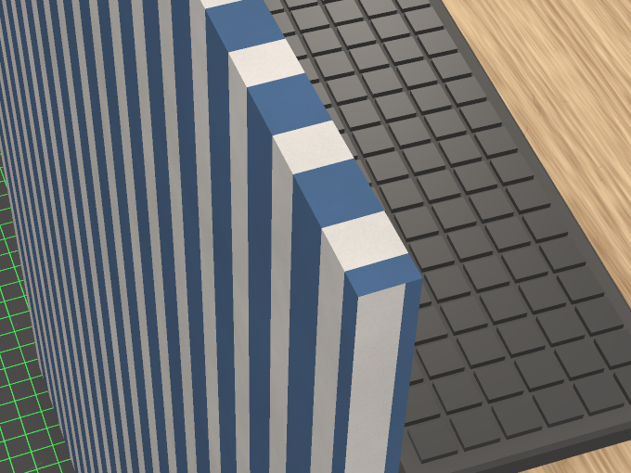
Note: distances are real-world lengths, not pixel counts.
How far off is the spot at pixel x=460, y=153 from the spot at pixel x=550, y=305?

0.1 m

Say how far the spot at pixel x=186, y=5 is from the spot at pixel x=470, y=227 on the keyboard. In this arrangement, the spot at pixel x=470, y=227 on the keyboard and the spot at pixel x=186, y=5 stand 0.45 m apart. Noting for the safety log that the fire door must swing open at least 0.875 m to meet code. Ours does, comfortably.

0.45 m

